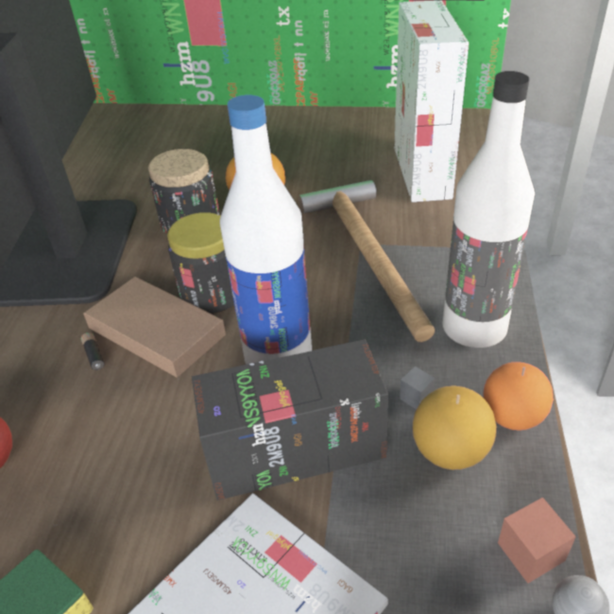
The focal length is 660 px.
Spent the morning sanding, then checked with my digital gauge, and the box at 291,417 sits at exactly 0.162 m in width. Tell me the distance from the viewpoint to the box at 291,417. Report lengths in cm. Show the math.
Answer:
True size = 16.2 cm (as stated)
Edge pixels: (201, 439), (387, 392)
Size in the image = sqrt((387 - 201)^2 + (439 - 392)^2) = 192 px
Distance from the camera = focal length * true size / size in the image = 660 * 16.2 / 192 = 55.7 cm
